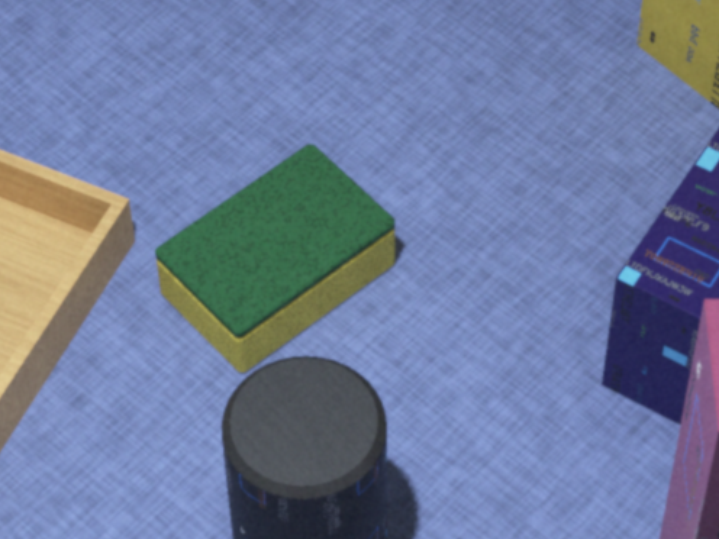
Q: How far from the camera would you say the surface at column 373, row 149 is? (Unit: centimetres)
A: The surface at column 373, row 149 is at a depth of 130.9 cm.
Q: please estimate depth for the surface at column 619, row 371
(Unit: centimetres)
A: The distance between the lens and the surface at column 619, row 371 is 120.4 cm.
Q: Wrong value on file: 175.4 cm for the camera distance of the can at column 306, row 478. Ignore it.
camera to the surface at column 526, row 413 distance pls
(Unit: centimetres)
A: The distance from the camera to the surface at column 526, row 413 is 121.4 cm.
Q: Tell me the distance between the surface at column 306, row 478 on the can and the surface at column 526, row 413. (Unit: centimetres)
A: The straight-line distance between the surface at column 306, row 478 on the can and the surface at column 526, row 413 is 18.2 cm.
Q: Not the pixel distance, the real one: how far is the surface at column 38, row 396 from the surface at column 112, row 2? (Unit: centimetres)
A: A straight line from the surface at column 38, row 396 to the surface at column 112, row 2 would be 26.2 cm long.
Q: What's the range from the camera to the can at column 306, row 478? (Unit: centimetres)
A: The depth of the can at column 306, row 478 is 106.8 cm.
